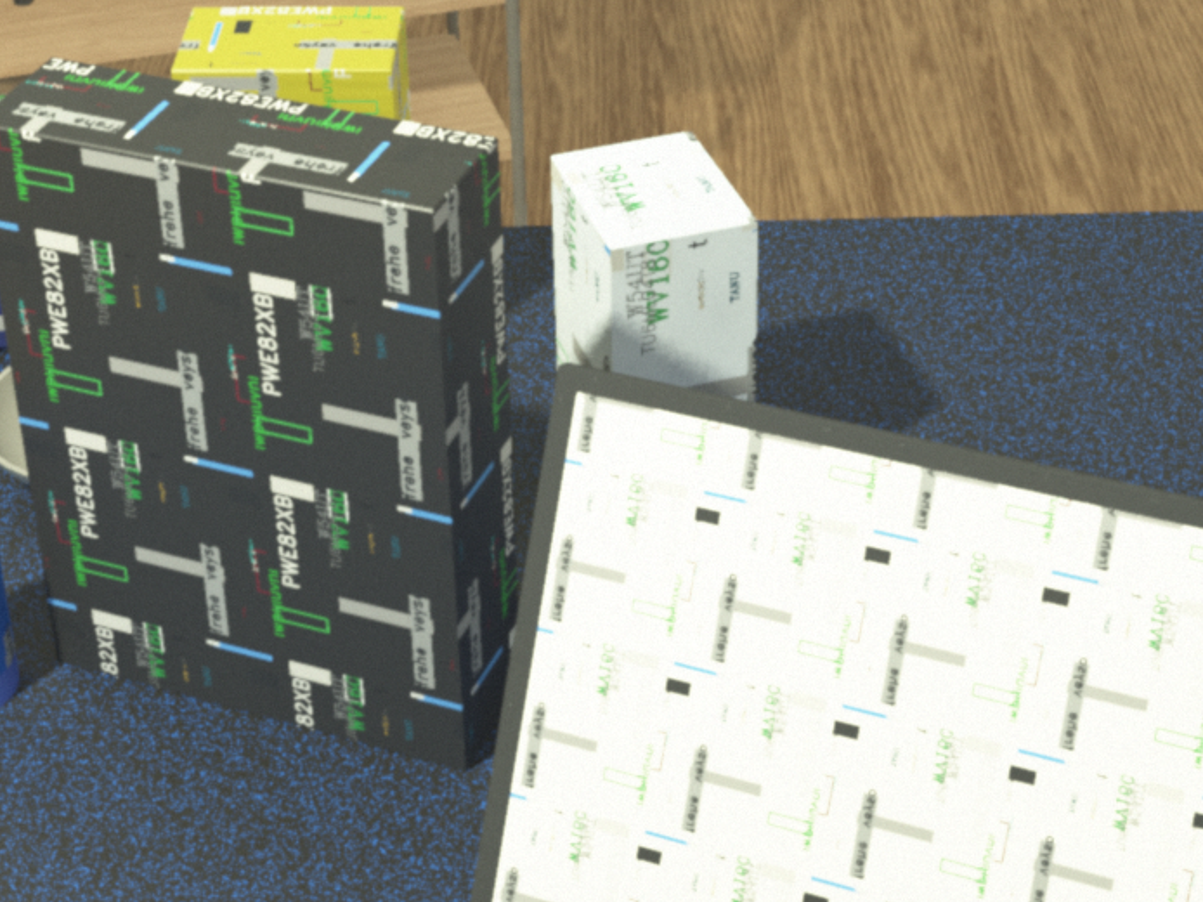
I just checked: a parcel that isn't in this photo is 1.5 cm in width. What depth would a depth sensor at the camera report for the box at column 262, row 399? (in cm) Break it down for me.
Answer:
Physical size: about 20.2 cm
Opposite edges: (20, 423), (508, 402)
Apparent size = sqrt((508 - 20)^2 + (423 - 402)^2) = 488 px
Focal length: about 2750 px
Depth = focal length * physical size / apparent size = 2750 * 20.2 / 488 = 113.8 cm
